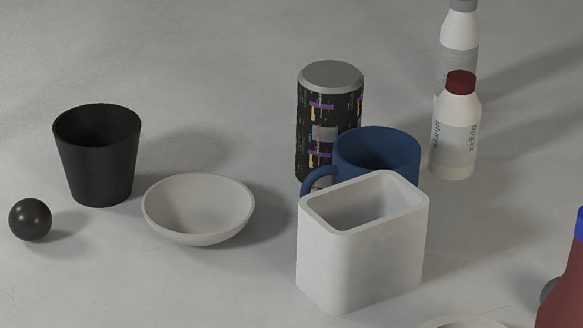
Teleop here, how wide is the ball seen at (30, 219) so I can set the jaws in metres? That'd be about 0.04 m.
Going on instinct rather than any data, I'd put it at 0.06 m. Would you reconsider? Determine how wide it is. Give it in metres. I'd say 0.04 m.
